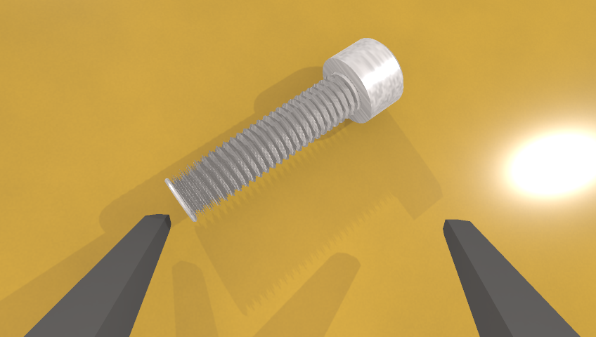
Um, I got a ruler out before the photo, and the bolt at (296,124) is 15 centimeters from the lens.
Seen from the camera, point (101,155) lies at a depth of 15.8 centimeters.
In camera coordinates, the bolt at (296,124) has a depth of 15 centimeters.
